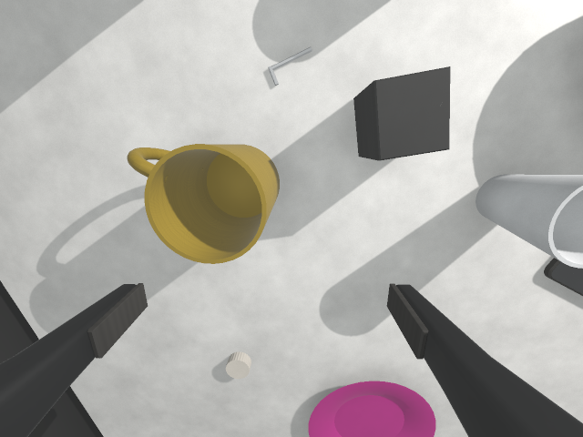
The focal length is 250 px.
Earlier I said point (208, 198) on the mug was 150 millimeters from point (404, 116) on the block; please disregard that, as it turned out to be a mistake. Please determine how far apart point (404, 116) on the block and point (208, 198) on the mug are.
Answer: Around 191 millimeters.
